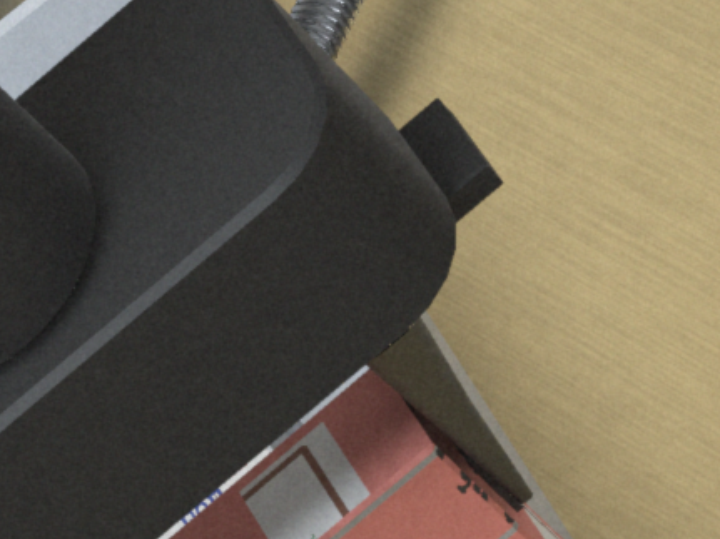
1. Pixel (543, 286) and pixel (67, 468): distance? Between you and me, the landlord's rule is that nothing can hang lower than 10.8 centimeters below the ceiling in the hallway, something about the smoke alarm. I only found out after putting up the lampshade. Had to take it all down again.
50 centimeters
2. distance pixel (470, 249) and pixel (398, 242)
50.8 centimeters
